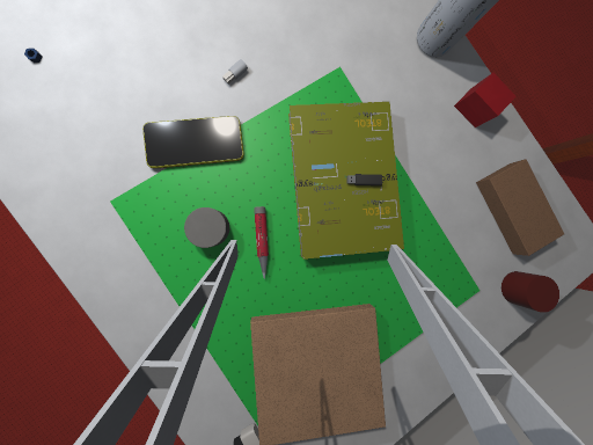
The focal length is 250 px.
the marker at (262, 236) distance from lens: 372 mm
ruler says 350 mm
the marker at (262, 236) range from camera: 350 mm
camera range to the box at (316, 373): 344 mm
